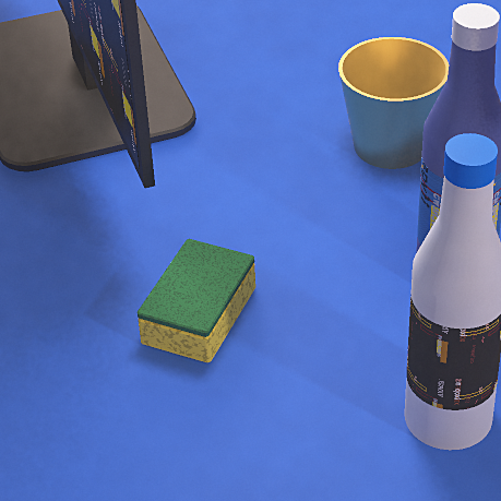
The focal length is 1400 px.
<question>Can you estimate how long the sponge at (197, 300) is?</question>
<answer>89 mm.</answer>
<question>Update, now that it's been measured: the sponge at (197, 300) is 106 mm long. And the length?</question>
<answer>106 mm.</answer>
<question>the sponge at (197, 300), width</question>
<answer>74 mm.</answer>
